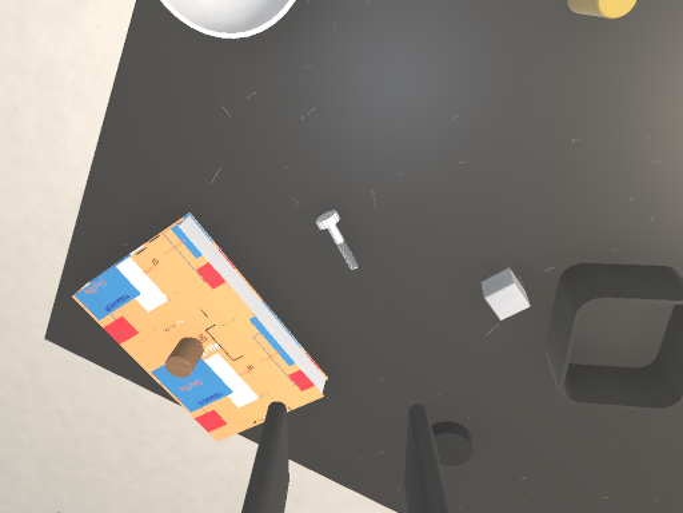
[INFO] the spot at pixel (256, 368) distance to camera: 0.475 m
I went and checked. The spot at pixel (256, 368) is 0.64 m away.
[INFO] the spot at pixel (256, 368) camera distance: 0.64 m
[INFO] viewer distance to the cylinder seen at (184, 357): 0.6 m
